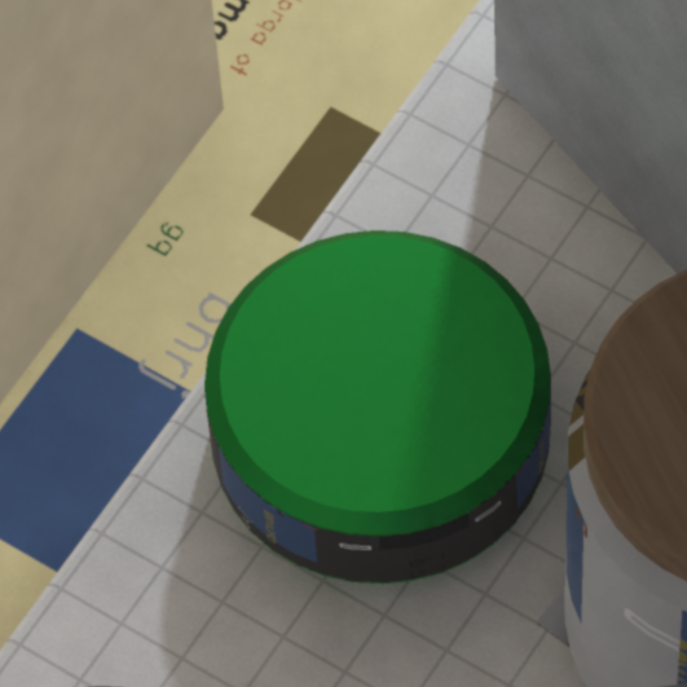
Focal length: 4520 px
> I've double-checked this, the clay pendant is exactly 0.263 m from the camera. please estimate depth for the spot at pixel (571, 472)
Around 1.028 m.
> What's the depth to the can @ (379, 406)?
It's roughly 1.1 m from the lens.
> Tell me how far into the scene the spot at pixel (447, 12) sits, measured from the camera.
It's 1.957 m away.
